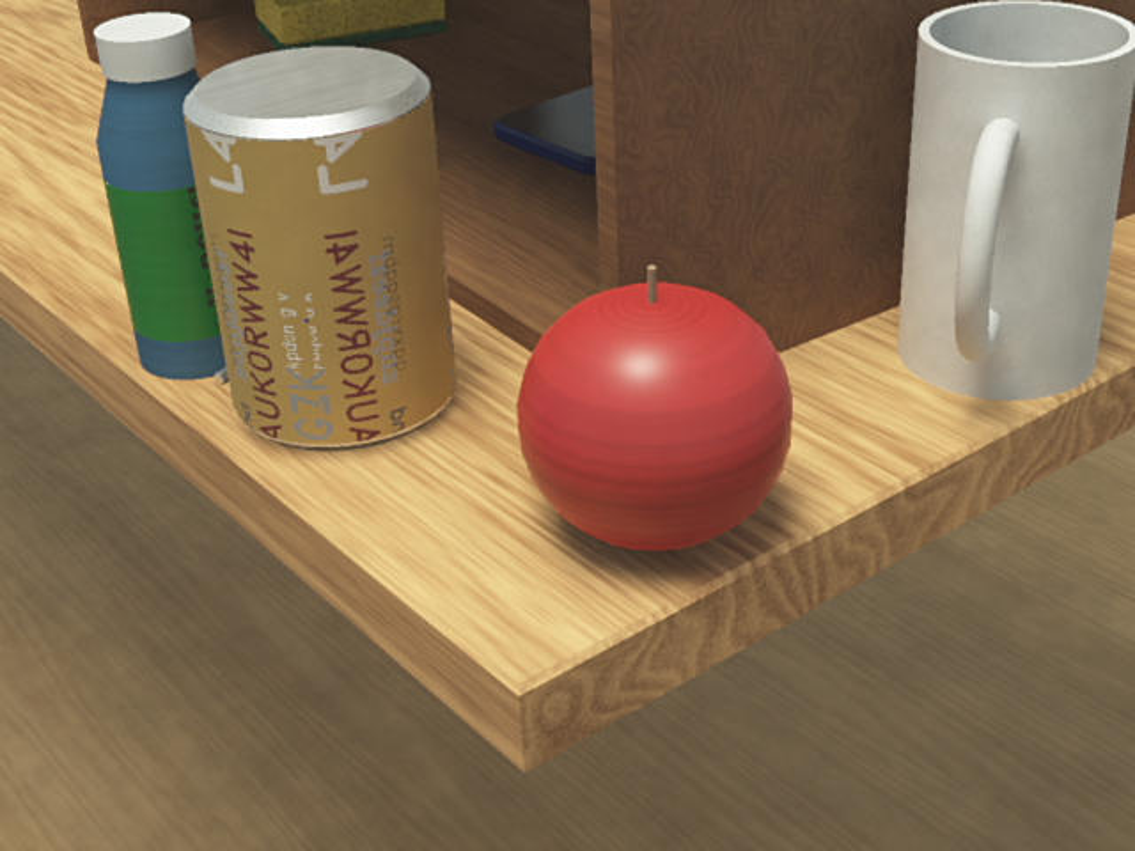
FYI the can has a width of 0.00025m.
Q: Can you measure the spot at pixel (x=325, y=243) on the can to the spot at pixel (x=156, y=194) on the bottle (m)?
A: ~0.082m.
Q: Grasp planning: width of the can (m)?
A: Roughly 0.071m. The 0.00025m figure must have the wrong number or unit.
